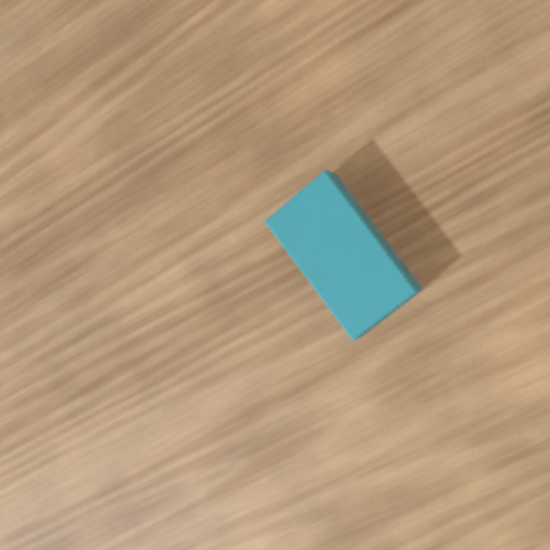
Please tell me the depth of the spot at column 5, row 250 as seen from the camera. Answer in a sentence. The spot at column 5, row 250 is at a depth of 16.2 inches.
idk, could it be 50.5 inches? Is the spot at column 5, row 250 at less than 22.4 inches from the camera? yes
